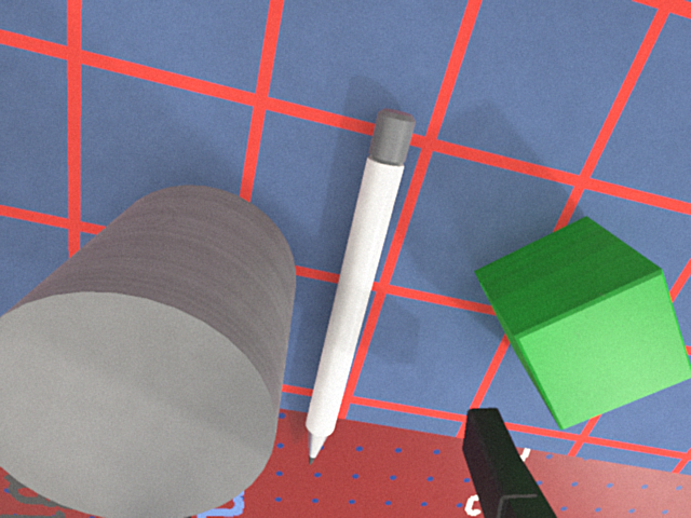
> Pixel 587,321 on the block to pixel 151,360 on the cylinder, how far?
about 3.2 inches
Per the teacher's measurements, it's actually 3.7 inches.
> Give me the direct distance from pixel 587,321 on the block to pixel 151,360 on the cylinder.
3.7 inches
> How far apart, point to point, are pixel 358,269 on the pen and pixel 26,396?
about 3.1 inches
